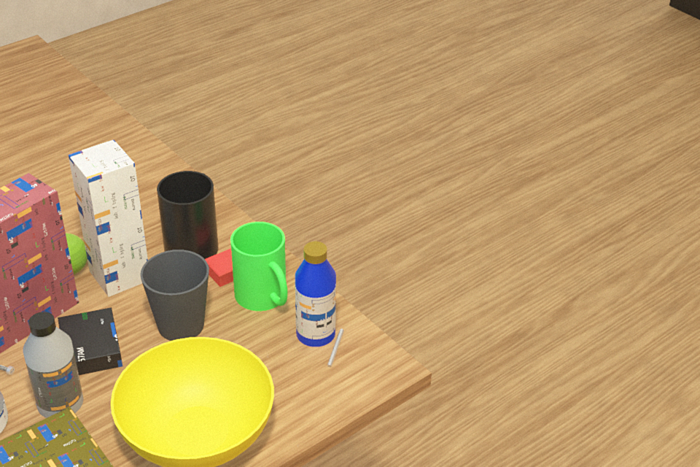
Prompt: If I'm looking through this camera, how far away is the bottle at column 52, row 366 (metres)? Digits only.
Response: 1.28

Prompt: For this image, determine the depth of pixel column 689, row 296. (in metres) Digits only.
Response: 2.74

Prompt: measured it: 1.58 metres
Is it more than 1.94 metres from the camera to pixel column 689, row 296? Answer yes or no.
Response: No

